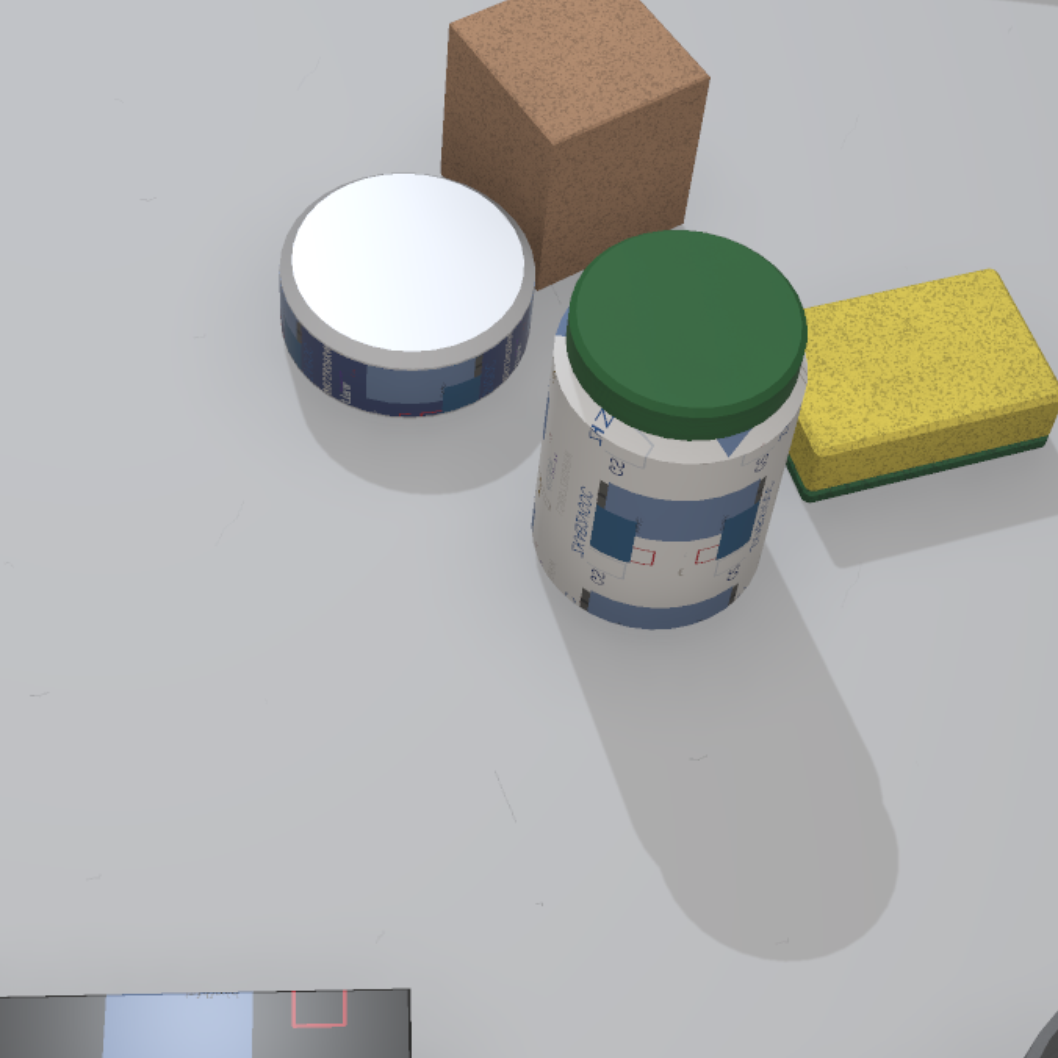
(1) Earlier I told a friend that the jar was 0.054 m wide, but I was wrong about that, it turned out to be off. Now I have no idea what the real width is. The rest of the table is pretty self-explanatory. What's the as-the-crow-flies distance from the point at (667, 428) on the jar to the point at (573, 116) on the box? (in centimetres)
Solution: 15.4 cm
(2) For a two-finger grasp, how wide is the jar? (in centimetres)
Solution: 7.2 cm
